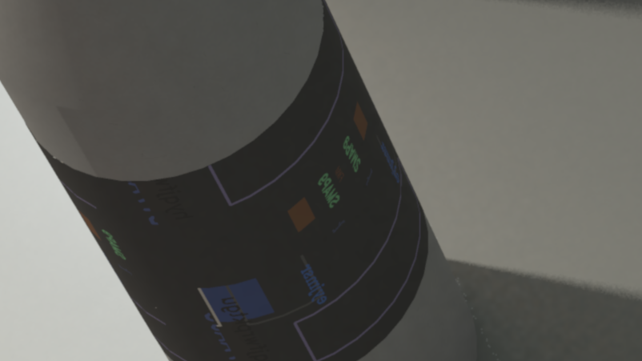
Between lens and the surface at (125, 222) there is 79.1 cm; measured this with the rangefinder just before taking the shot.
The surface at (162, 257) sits 79.9 cm from the camera.
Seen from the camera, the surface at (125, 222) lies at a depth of 79.1 cm.
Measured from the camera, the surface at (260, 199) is 78.5 cm away.
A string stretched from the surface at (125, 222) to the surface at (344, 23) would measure 18.2 cm.
